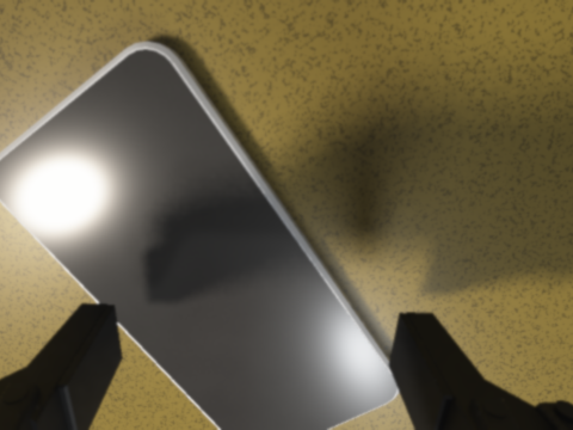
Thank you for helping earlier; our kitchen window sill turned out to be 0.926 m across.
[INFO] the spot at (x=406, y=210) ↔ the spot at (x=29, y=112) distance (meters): 0.129
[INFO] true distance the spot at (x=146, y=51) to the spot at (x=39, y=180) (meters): 0.054
